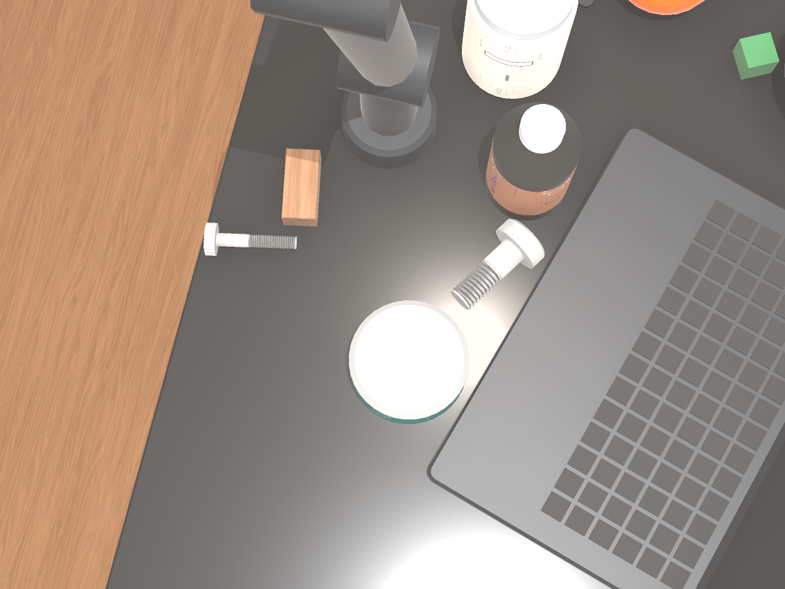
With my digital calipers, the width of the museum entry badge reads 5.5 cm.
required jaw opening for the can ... 8.4 cm
